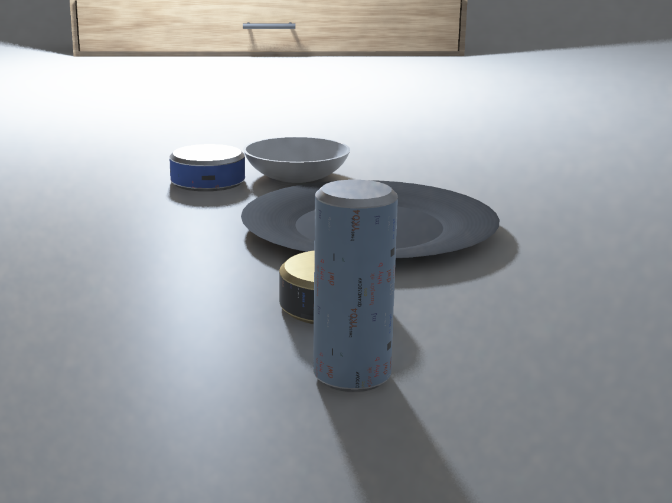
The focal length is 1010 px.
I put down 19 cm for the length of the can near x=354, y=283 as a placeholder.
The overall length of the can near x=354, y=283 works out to 14 cm.
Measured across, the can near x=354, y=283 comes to 5 cm.
